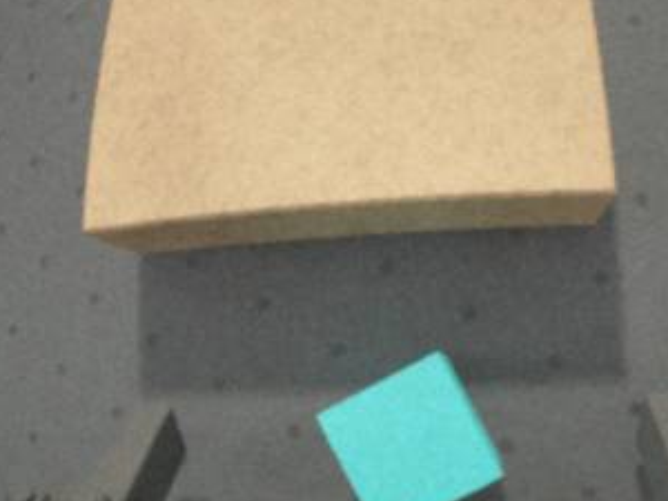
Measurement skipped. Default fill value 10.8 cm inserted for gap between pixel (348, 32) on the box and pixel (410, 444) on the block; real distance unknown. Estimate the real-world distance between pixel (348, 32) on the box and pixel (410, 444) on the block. 8.1 cm
